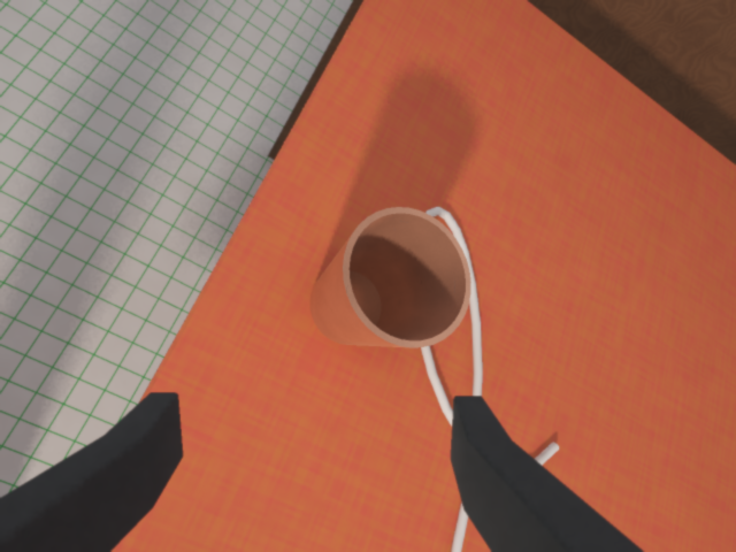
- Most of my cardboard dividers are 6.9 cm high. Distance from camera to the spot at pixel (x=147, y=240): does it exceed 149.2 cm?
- No.
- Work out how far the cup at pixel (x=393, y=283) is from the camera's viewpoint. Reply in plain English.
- I'd say 30.7 cm.
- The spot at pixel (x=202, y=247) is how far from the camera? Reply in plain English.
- Close to 107.7 cm.
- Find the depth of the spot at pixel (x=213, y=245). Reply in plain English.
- Roughly 108.6 cm.
